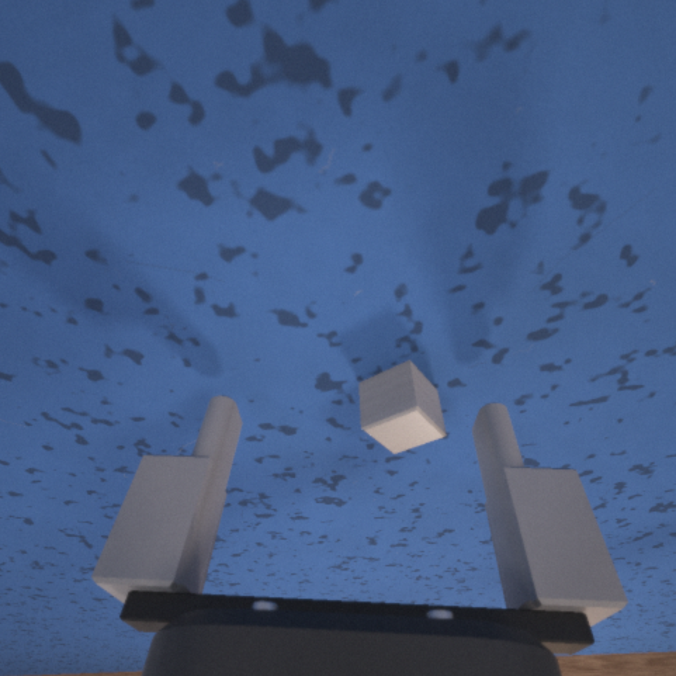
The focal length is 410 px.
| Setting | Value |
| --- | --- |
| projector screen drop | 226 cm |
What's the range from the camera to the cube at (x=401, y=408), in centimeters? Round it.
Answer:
Along the camera's viewing axis, the cube at (x=401, y=408) is 12 cm out.
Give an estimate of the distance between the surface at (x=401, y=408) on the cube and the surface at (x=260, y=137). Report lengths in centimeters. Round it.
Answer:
From the surface at (x=401, y=408) on the cube to the surface at (x=260, y=137) it is 8 cm.
